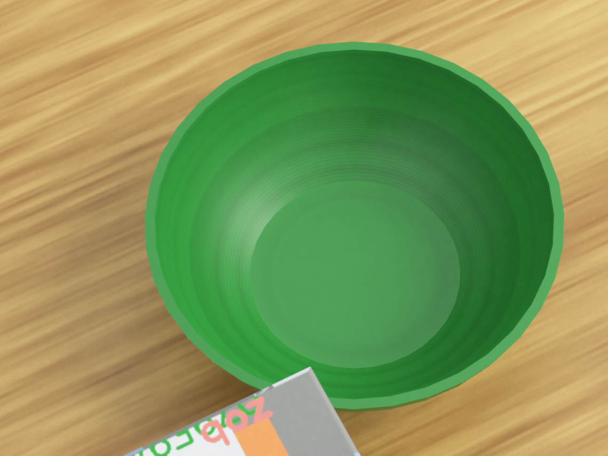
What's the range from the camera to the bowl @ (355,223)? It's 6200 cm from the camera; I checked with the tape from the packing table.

I think there's been a mix-up: it looks like 59.5 cm, not 6200 cm.

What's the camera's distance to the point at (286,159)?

59.8 cm

